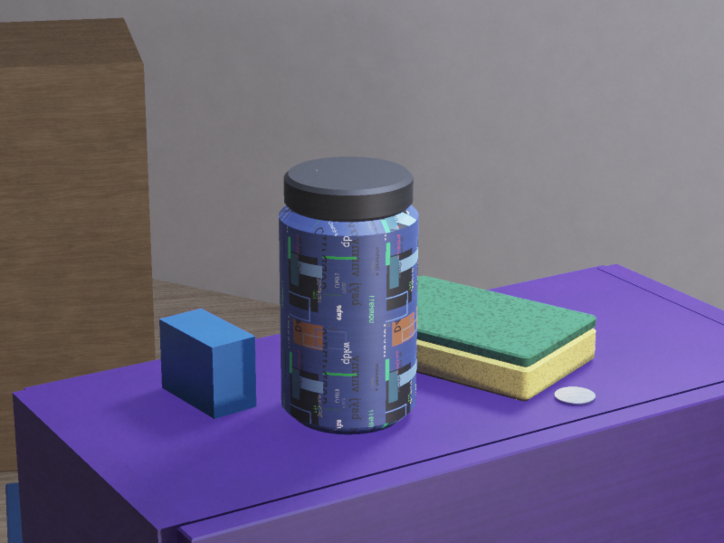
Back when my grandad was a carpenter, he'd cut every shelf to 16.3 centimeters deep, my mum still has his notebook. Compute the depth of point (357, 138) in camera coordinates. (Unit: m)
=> 4.225 m.
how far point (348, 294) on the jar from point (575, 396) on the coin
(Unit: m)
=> 0.138 m.
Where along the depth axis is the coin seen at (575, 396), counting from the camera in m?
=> 0.855 m.
